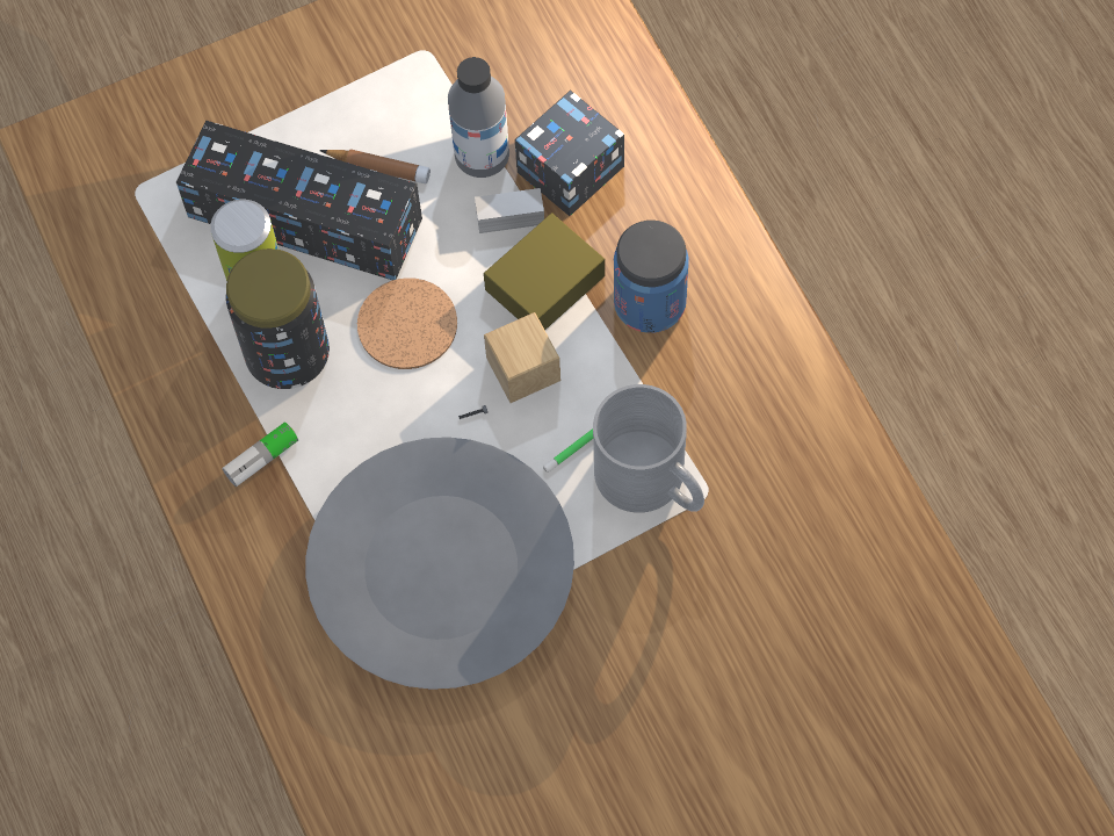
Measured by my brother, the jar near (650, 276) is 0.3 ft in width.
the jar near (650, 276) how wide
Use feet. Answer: 0.3 ft.
